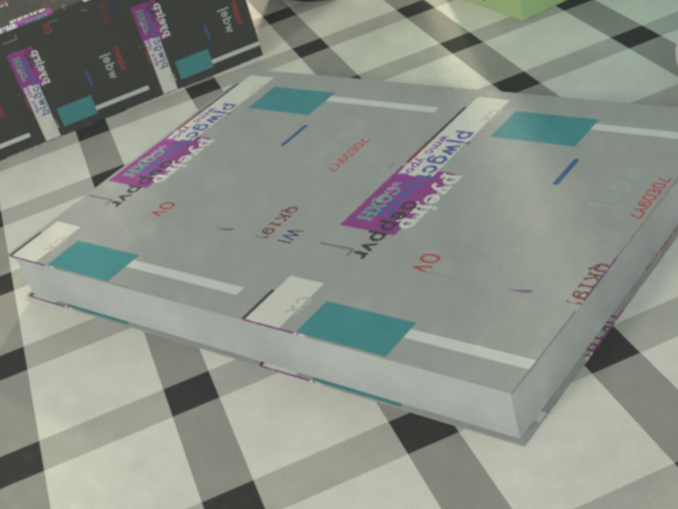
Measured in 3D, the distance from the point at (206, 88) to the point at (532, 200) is 9.6 in.
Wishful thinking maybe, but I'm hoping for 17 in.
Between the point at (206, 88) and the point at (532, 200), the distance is 9.6 in.
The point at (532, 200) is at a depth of 14.9 in.
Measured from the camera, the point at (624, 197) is 14.4 in away.
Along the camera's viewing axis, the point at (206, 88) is 22.6 in out.
